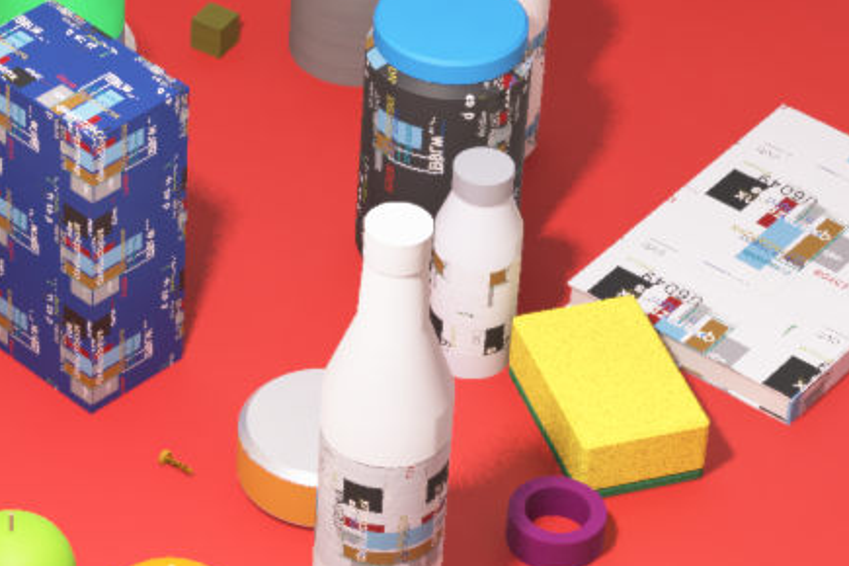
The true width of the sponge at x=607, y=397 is 7 centimetres.
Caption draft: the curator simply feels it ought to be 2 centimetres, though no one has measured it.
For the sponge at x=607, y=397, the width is 7 centimetres.
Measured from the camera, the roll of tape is 199 centimetres away.
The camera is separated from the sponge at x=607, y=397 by 201 centimetres.
